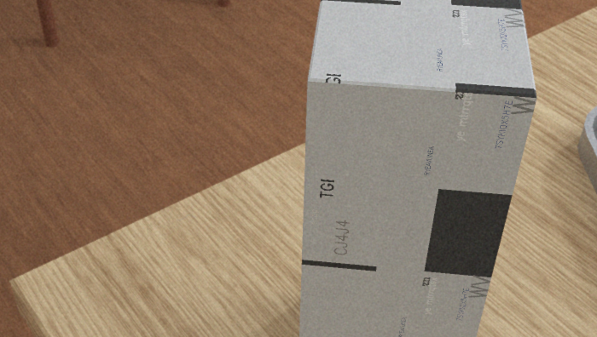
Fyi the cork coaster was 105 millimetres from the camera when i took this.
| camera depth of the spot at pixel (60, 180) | 1470 millimetres. |
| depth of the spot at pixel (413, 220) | 311 millimetres. |
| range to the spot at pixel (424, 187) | 300 millimetres. |
